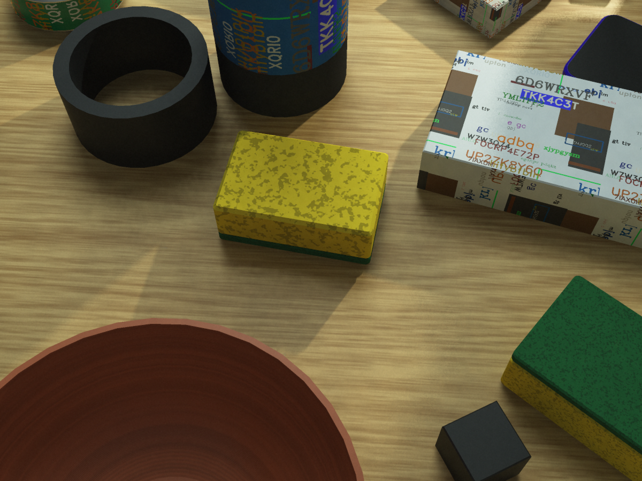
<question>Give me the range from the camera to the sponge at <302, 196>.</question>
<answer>Approximately 17.8in.</answer>
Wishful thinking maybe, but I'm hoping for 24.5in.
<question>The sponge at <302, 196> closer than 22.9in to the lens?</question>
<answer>Yes.</answer>
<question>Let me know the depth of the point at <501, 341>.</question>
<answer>Approximately 17.4in.</answer>
